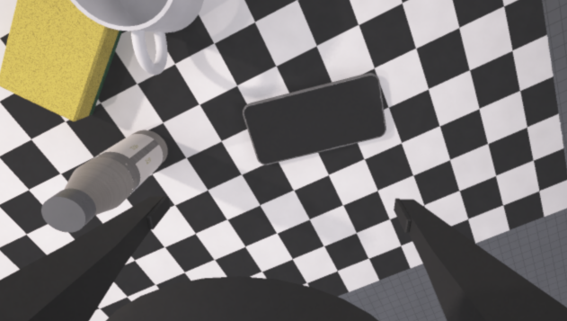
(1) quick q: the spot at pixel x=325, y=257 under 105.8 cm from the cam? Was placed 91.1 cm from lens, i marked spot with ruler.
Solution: Yes
